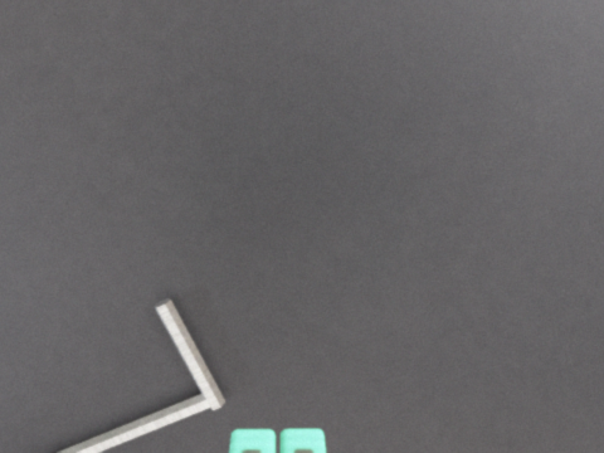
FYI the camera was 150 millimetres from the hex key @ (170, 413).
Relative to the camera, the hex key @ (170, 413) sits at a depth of 150 millimetres.
